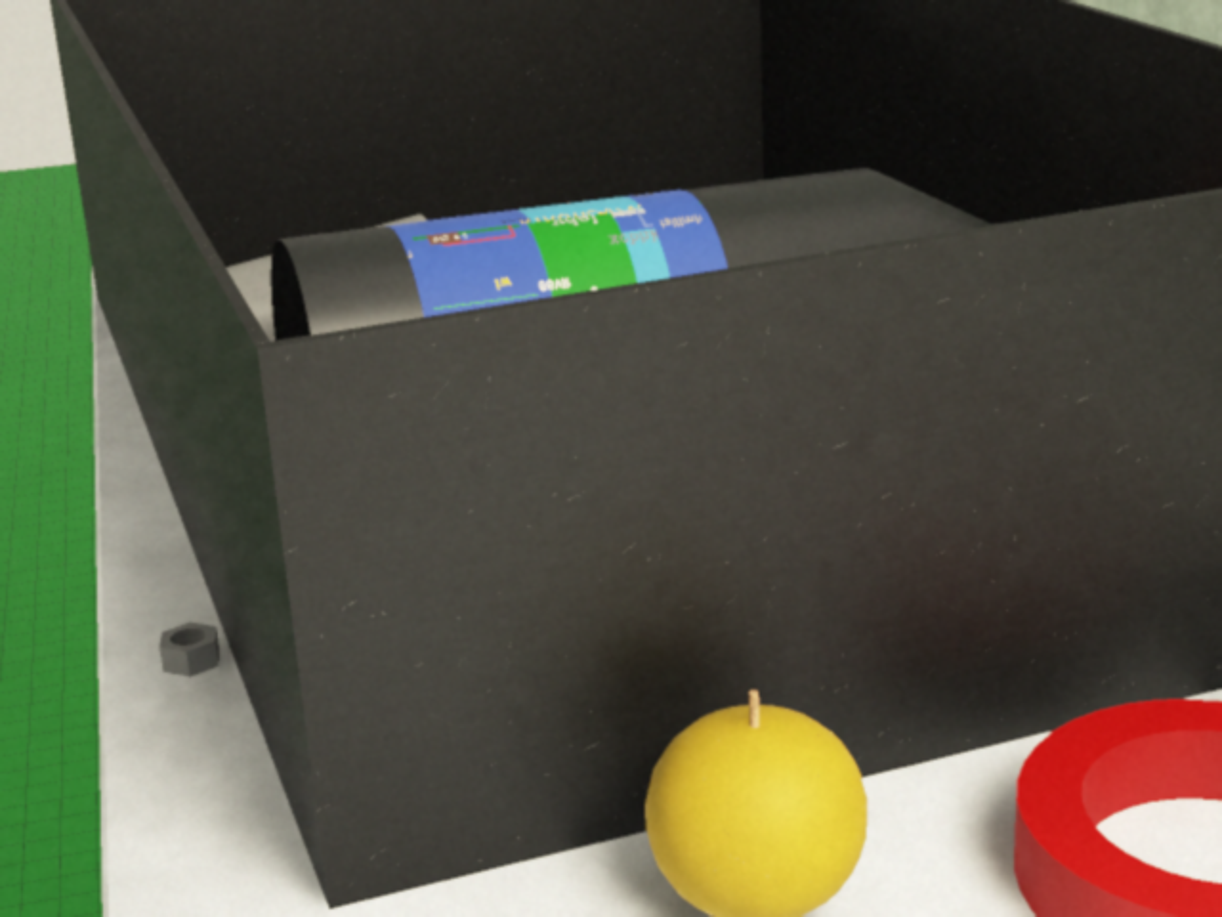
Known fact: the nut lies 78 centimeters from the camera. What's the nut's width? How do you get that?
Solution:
Distance = 78.0 cm, as given
Edge pixels: (161, 649), (218, 649)
Apparent size = 218 − 161 = 57 px
Focal length ≈ 1980 px
Real size = distance × apparent size / focal length = 78.0 × 57 / 1980 = 2.2 cm
